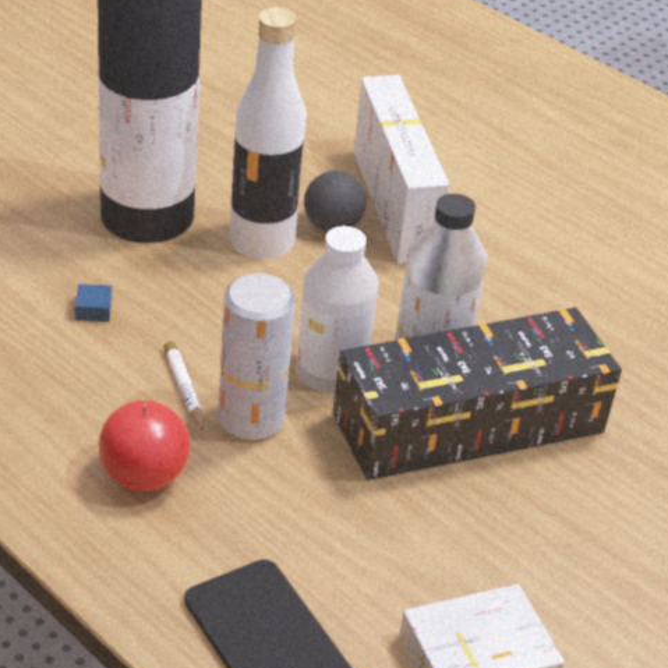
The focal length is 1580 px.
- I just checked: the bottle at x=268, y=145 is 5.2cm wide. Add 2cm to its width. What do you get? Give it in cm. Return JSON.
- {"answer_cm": 7.2}
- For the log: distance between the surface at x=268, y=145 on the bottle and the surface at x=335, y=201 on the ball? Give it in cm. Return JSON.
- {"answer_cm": 9.5}
